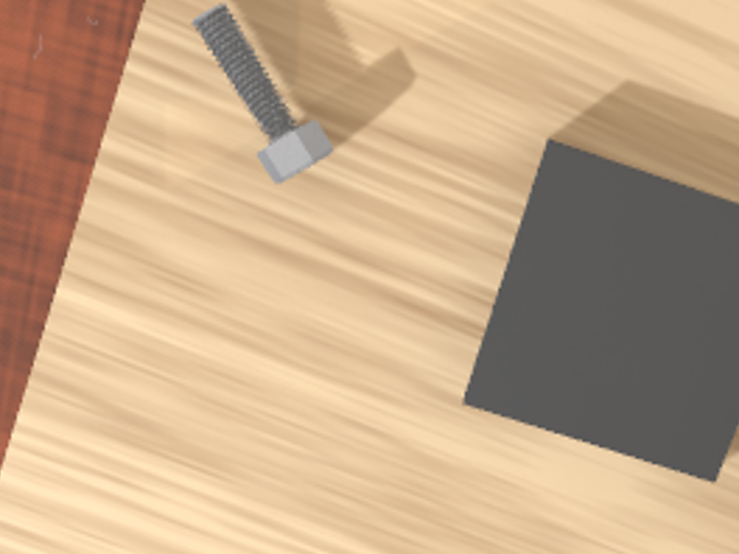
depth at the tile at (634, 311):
24 centimeters
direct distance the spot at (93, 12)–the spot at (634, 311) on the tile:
12.6 centimeters
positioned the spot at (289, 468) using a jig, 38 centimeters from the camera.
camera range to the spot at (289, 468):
38 centimeters
